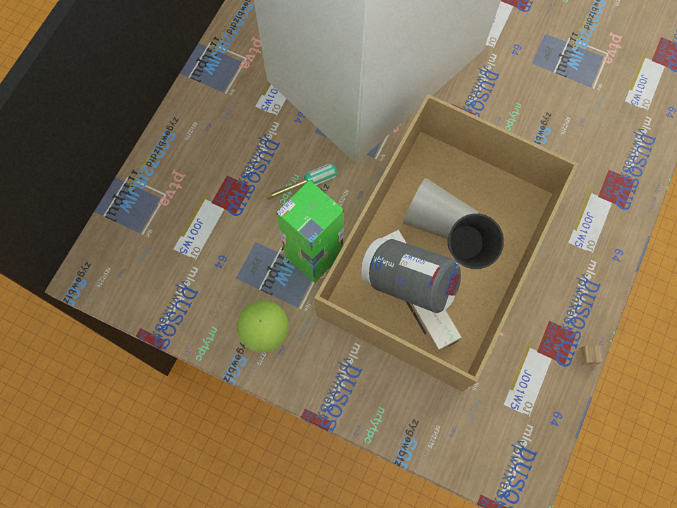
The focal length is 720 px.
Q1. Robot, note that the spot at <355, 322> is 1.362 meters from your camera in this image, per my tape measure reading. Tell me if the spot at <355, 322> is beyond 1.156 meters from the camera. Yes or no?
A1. yes

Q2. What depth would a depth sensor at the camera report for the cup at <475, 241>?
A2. around 1.445 meters

